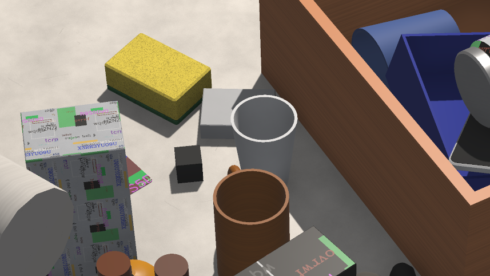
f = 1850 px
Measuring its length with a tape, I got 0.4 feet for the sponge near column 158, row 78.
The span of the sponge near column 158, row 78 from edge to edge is 0.3 feet.
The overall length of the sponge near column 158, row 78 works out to 0.4 feet.
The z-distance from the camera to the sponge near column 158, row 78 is 7.4 feet.
